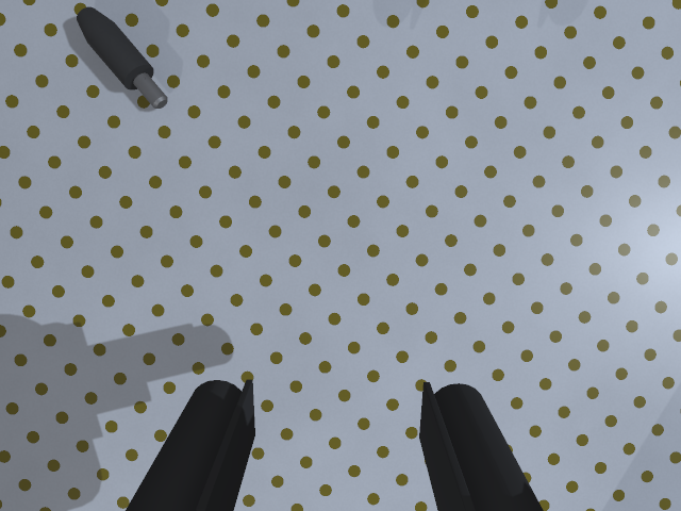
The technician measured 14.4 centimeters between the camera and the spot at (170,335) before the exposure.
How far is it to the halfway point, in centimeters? 7.2 centimeters.
